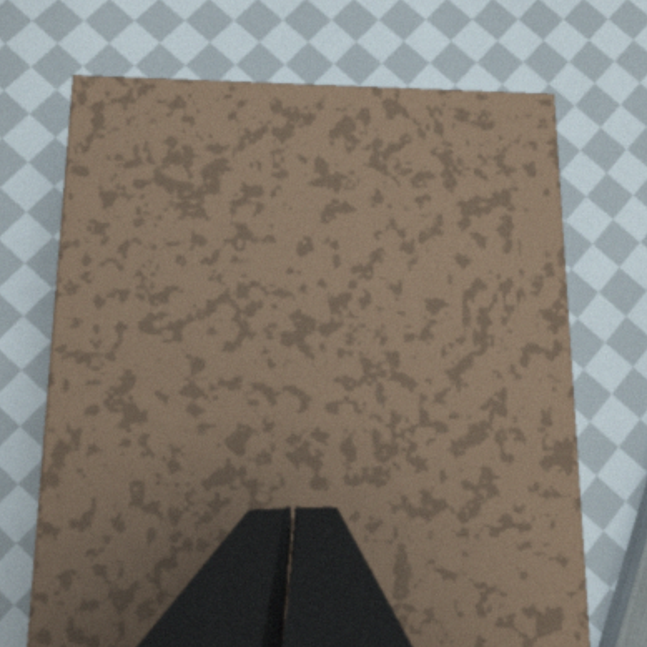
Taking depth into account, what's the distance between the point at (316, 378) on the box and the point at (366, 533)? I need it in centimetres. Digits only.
3.5
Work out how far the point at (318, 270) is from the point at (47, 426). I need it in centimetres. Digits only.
6.9
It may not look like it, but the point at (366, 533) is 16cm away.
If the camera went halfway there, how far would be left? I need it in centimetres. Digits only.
8
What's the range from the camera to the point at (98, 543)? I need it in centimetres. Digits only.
15.7
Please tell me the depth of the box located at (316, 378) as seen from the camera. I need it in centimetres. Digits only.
16.5
